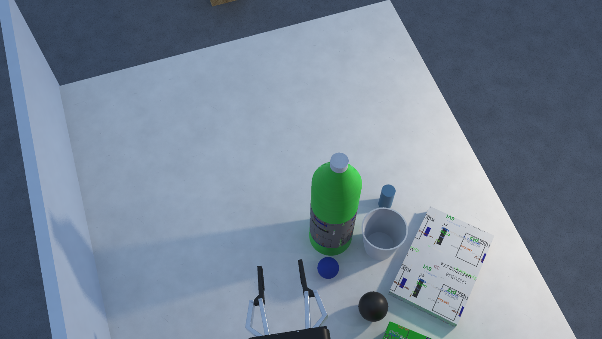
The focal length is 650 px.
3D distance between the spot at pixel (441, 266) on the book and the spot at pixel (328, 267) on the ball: 23 centimetres
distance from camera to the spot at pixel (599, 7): 274 centimetres
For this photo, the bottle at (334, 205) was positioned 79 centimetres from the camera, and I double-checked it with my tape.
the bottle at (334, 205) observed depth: 79 centimetres
